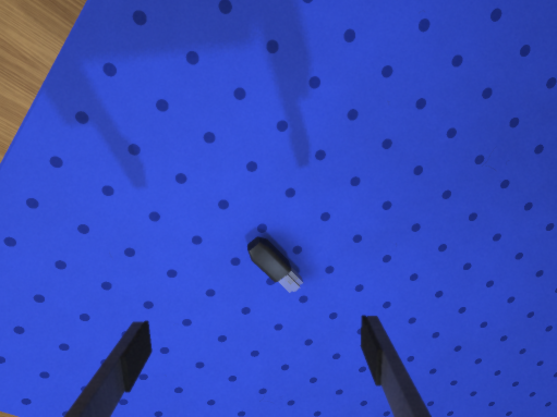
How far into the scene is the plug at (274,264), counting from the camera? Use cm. Around 22.4 cm.
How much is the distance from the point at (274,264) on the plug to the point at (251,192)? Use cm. Around 4.7 cm.
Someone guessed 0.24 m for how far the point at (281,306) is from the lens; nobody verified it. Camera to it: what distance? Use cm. Around 25.6 cm.
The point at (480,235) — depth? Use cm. Around 25.7 cm.
